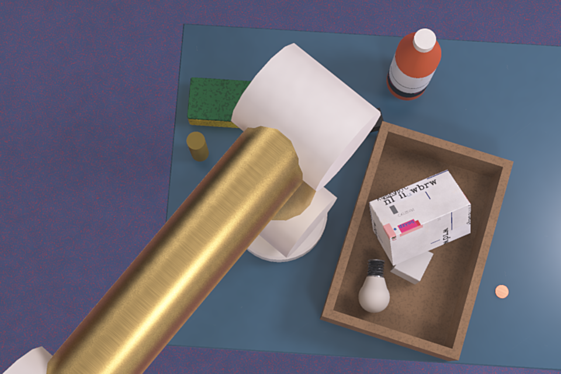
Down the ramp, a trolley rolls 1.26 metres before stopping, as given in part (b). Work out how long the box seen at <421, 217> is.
About 0.14 metres
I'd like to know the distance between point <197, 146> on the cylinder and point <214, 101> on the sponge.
About 0.09 metres
